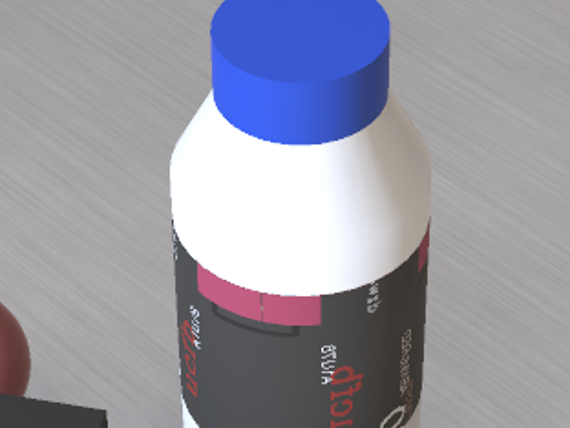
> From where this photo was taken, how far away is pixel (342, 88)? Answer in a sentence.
The depth of pixel (342, 88) is 0.369 m.
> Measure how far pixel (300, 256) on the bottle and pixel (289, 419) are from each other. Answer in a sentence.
From pixel (300, 256) on the bottle to pixel (289, 419) it is 0.039 m.
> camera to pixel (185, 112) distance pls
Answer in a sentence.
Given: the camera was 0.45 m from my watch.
Seen from the camera, pixel (185, 112) lies at a depth of 0.517 m.
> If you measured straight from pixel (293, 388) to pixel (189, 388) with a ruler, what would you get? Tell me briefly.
Straight-line distance, pixel (293, 388) to pixel (189, 388): 0.027 m.
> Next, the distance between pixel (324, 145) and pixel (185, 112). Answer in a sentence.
Between pixel (324, 145) and pixel (185, 112), the distance is 0.145 m.
